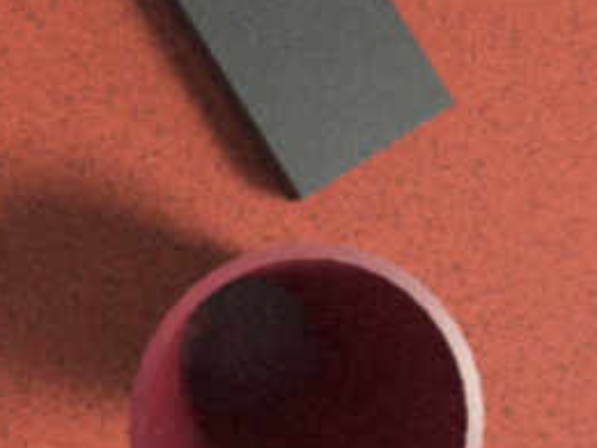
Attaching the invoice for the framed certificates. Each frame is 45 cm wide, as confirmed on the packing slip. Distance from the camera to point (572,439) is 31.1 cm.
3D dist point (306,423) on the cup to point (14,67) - 13.7 cm
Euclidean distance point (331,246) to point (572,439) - 16.4 cm
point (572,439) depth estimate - 31.1 cm
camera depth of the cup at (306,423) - 27 cm
